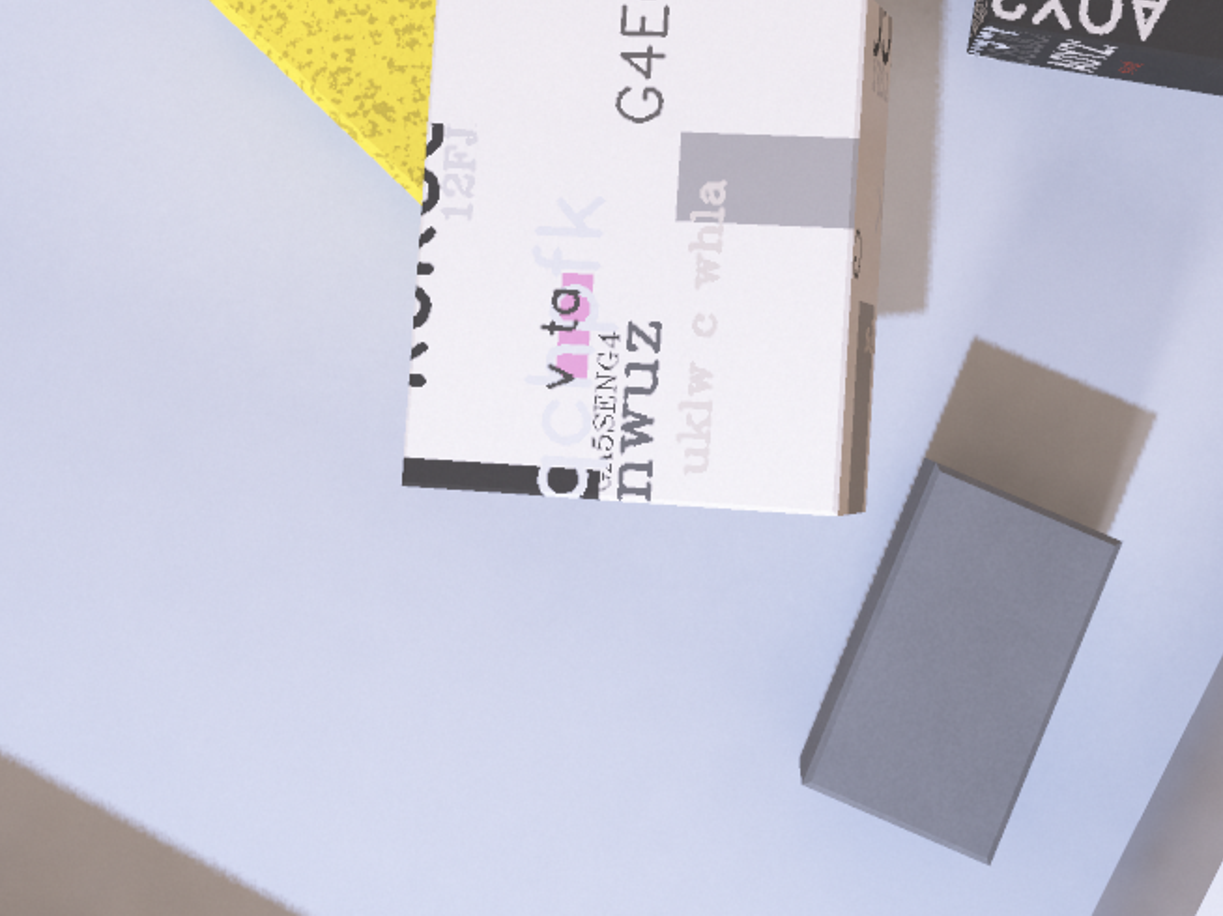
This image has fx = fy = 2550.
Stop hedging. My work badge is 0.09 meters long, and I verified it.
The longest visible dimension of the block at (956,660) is 0.06 meters.
